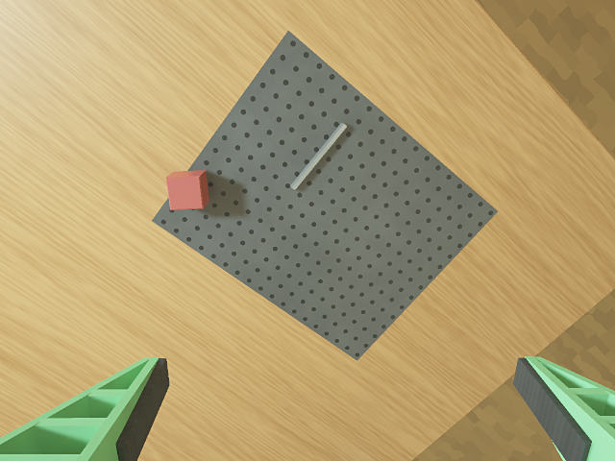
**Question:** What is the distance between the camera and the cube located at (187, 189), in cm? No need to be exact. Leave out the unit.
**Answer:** 37

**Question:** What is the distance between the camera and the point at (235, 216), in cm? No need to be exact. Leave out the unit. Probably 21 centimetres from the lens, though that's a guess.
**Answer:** 41

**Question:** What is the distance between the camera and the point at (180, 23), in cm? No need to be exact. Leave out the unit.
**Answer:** 35

